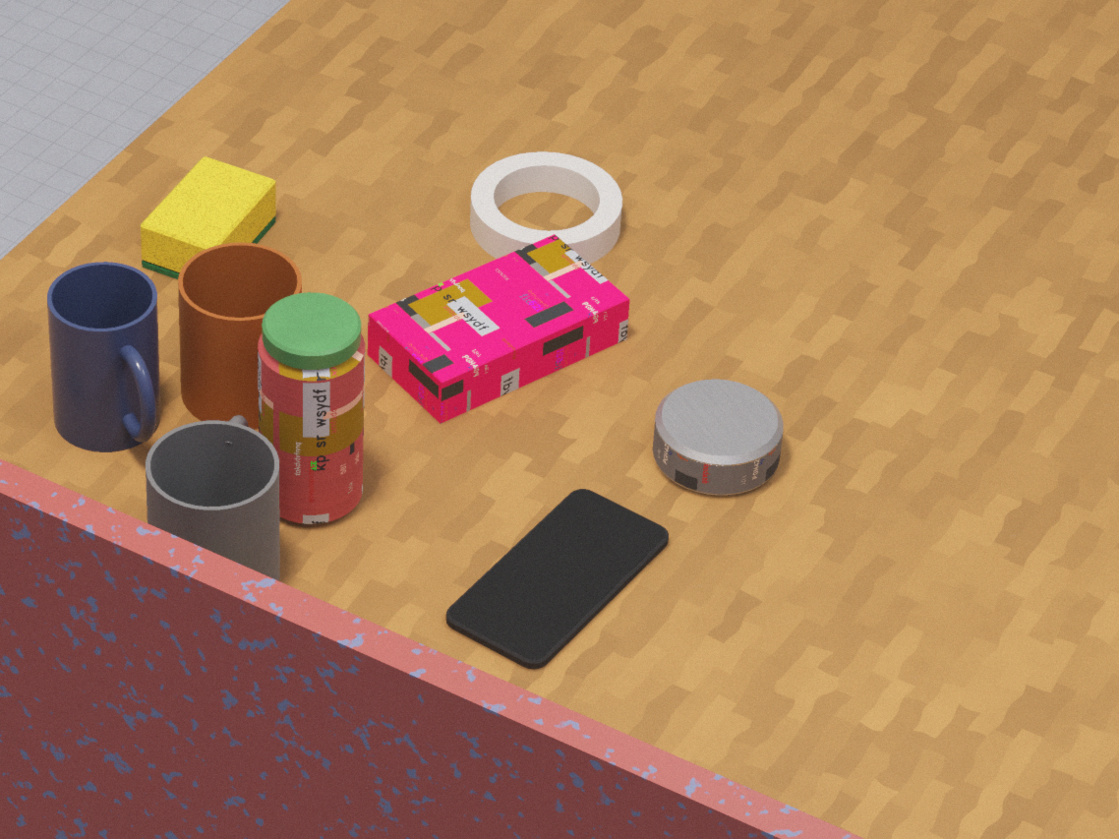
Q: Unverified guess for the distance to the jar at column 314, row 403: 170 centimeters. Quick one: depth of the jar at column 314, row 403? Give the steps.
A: True size ≈ 6.6 cm
Edges: (259, 408), (363, 408)
Size in pixels = 363 − 259 = 104 px
Focal length ≈ 3650 px
Depth = focal length × true size / size in pixels = 3650 × 6.6 / 104 = 231.6 cm
